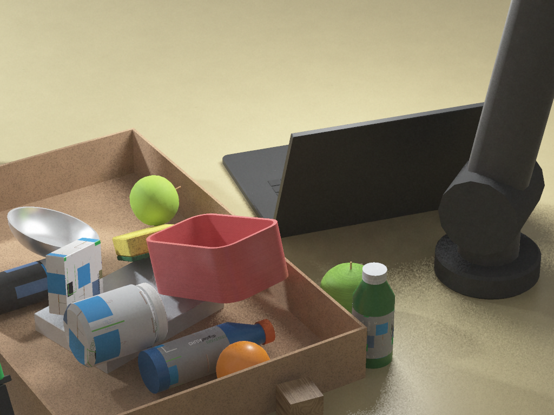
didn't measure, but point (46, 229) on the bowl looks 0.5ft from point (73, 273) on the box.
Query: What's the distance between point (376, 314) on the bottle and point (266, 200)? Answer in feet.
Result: 1.4ft
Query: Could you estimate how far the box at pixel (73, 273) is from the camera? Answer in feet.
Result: 7.5ft
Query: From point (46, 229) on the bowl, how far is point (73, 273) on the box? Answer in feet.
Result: 0.6ft
